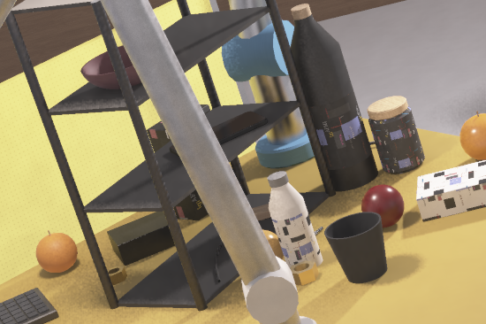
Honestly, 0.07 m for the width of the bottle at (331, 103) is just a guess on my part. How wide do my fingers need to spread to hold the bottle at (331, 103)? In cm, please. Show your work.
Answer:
Distance ≈ 316.5 cm
Edge pixels: (307, 102), (353, 88)
Span in pixels = √((353 - 307)² + (102 - 88)²) = 48 px
Focal length ≈ 1940 px
Real span = distance · span in pixels / focal length = 316.5 · 48 / 1940 = 7.8 cm
